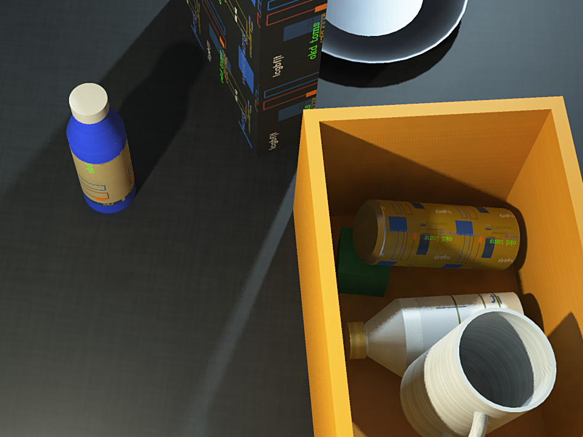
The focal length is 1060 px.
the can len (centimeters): 14
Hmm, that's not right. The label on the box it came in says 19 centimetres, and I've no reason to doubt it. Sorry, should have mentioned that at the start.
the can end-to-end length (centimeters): 19
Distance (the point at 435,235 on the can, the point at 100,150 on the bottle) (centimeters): 38
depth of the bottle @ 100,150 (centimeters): 116
